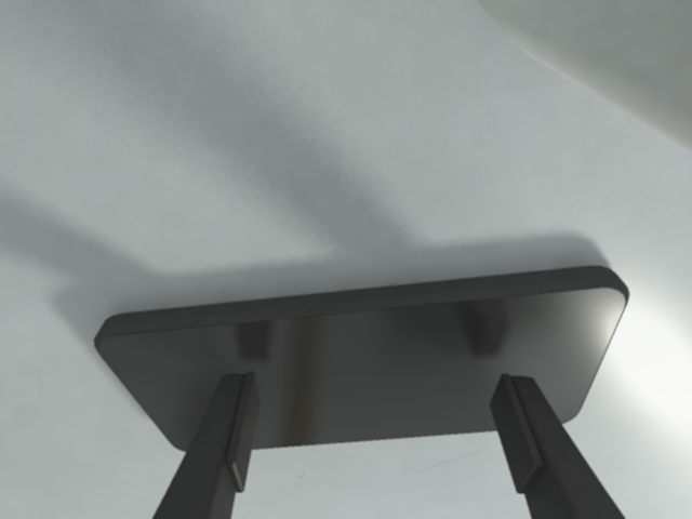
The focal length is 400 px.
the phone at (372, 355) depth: 117 mm
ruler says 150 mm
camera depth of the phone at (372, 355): 150 mm
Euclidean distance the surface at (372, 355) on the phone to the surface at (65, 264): 111 mm
